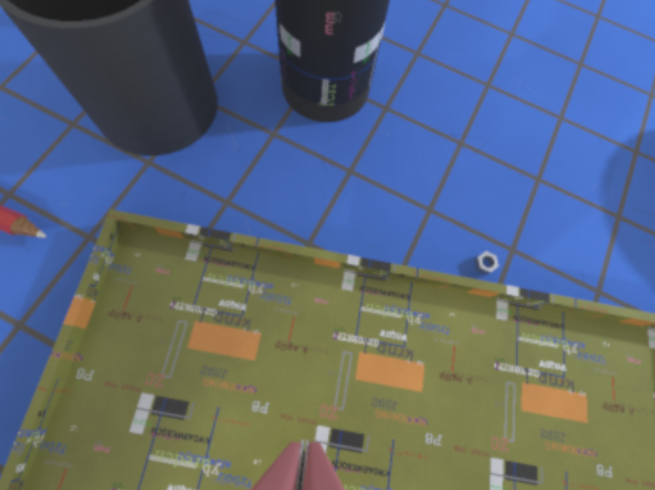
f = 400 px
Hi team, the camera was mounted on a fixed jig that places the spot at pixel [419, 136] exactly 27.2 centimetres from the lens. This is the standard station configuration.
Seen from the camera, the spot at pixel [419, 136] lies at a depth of 27.2 centimetres.
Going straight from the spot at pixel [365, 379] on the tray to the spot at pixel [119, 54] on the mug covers 19.7 centimetres.
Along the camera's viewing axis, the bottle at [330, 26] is 19.8 centimetres out.
